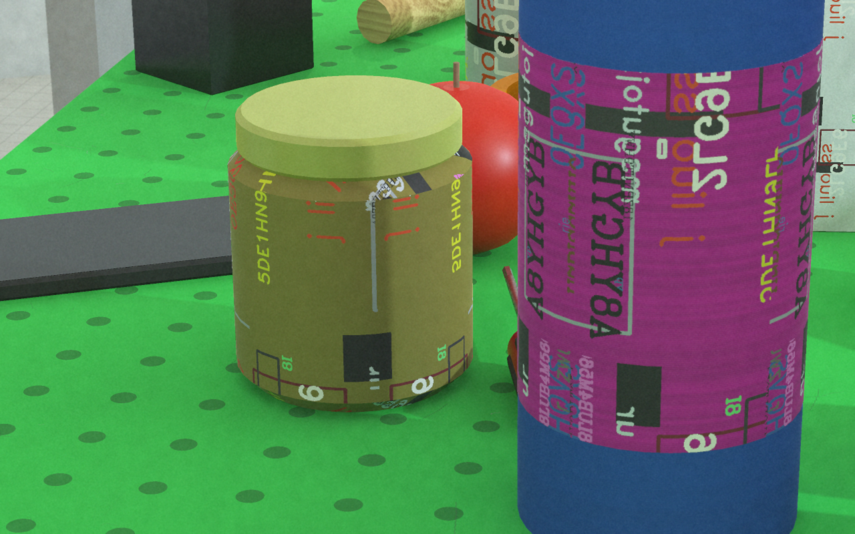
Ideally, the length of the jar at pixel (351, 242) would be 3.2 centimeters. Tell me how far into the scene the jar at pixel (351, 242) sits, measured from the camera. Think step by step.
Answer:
True span: about 12.3 cm
Edges: (349, 75), (351, 411)
Span in pixels = sqrt((351 - 349)^2 + (411 - 75)^2) = 336 px
Focal length: about 2240 px
Depth = focal length * true span / span in pixels = 2240 * 12.3 / 336 = 82.0 cm
